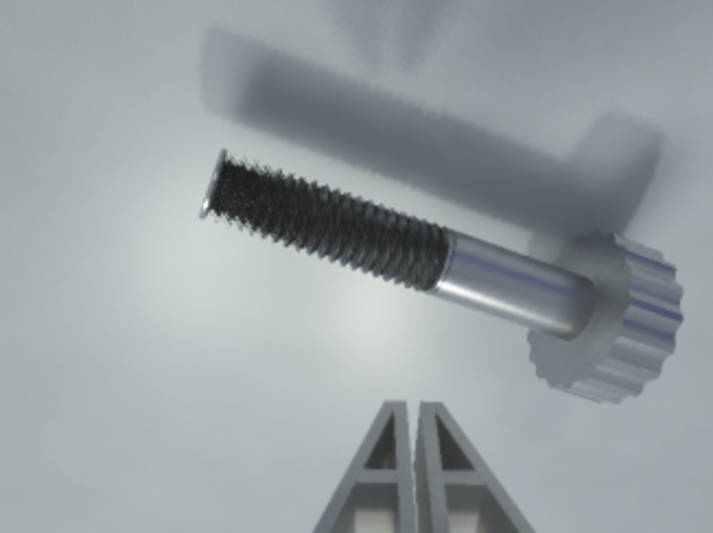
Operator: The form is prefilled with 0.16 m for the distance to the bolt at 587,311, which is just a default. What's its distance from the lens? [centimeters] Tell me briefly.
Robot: The camera is 14.4 centimeters from the bolt at 587,311.
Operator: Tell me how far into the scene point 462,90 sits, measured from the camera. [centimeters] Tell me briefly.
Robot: Estimated at 13.9 centimeters.
